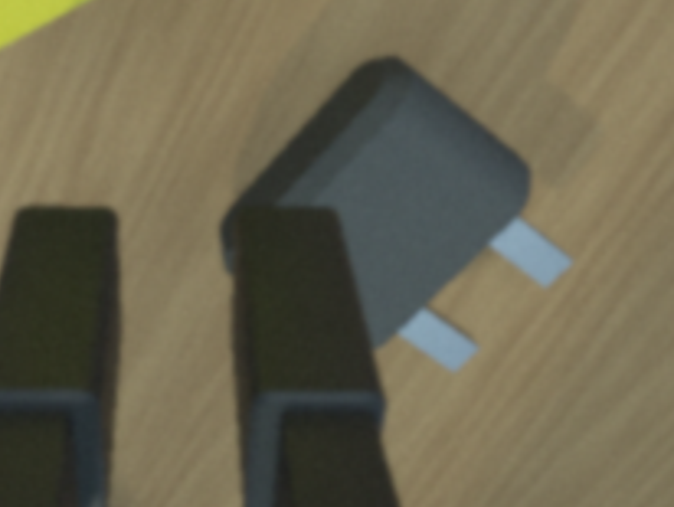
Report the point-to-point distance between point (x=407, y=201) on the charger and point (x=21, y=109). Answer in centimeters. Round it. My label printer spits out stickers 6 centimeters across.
Around 6 centimeters
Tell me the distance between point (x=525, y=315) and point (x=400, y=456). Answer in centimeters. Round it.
Around 4 centimeters
